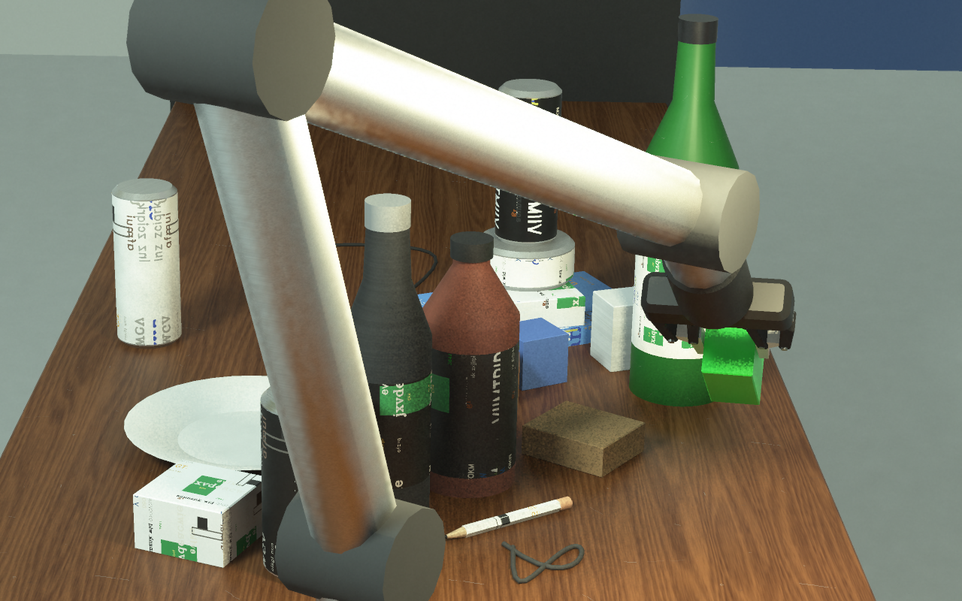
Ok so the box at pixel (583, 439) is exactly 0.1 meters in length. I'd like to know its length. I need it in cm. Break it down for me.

Physical size ~ 10.0 cm, as given
Answer: 10.0 cm
